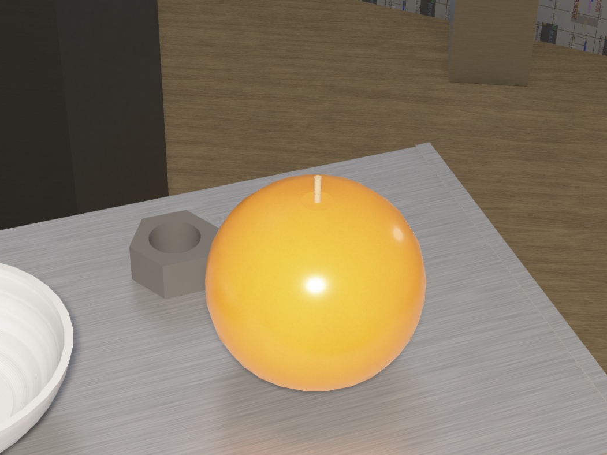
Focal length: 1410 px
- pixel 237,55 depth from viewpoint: 337.9 centimetres.
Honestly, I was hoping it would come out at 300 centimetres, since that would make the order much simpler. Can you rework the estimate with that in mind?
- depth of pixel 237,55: 337.9 centimetres.
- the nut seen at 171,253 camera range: 55.4 centimetres.
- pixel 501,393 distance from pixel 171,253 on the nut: 13.9 centimetres.
